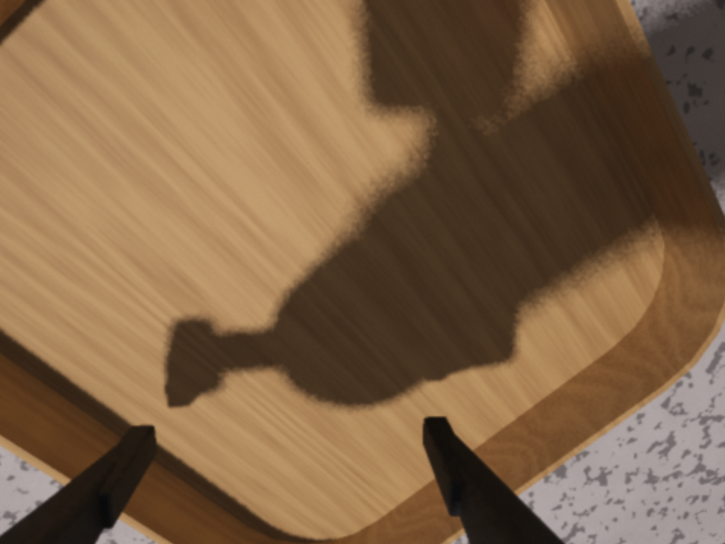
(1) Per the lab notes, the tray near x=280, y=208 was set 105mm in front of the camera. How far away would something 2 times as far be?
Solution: 210mm
